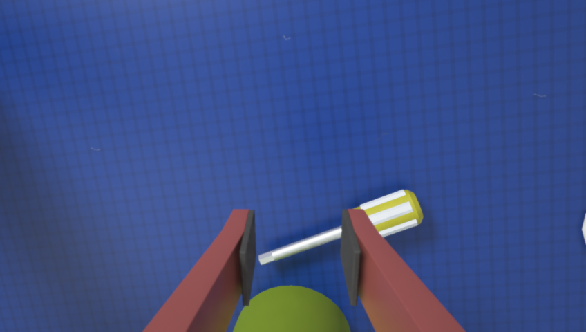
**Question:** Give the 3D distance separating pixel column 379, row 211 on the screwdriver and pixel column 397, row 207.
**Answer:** About 1 cm

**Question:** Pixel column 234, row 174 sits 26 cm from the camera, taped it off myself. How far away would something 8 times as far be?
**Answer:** 208 cm

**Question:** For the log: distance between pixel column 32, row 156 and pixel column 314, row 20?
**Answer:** About 21.2 cm

